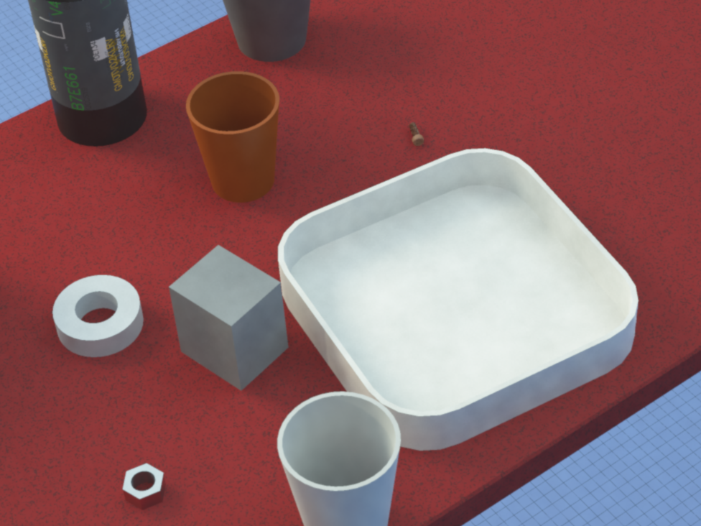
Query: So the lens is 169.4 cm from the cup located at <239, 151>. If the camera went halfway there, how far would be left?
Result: Going by the figure you gave, it's 84.7 cm.
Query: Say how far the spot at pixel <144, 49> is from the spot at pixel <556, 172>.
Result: 216.2 cm
